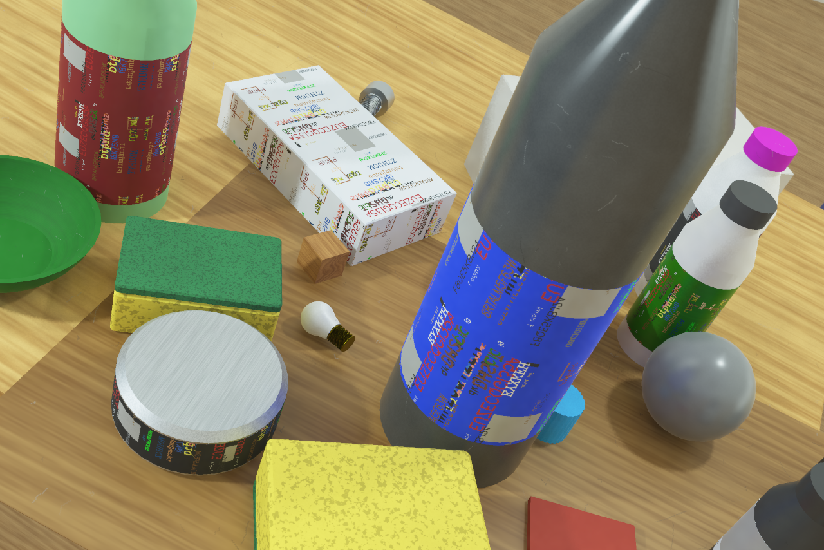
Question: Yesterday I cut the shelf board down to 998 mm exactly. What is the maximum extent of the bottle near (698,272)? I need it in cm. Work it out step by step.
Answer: Depth ≈ 57.5 cm
Edges: (639, 363), (759, 187)
Apparent size = √((759 - 639)² + (363 - 187)²) = 213 px
Focal length ≈ 910 px
True size = depth · apparent size / focal length = 57.5 · 213 / 910 = 13.5 cm
